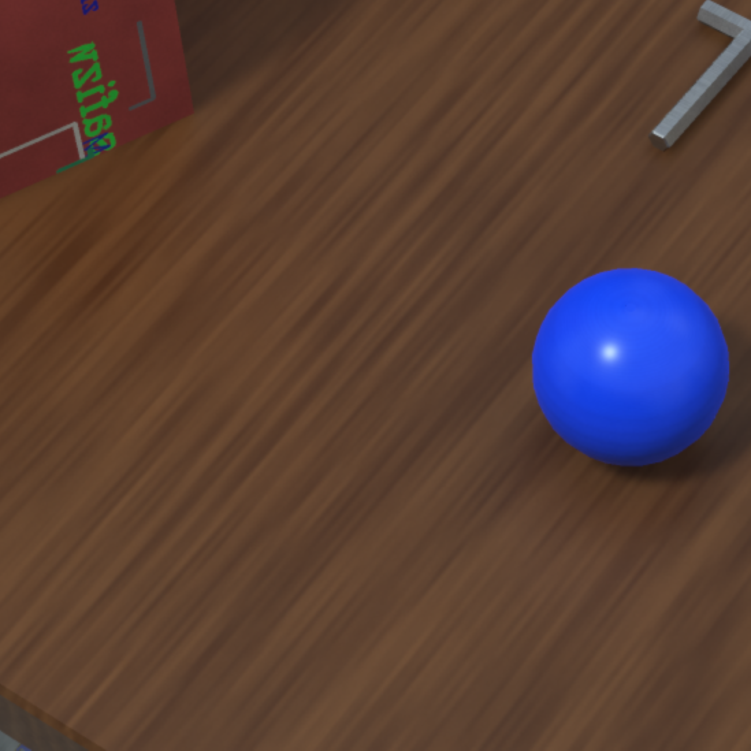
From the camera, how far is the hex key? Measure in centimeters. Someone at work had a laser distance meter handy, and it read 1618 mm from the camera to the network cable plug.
approx. 97.4 cm
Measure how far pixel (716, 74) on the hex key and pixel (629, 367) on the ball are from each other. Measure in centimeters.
approx. 15.5 cm
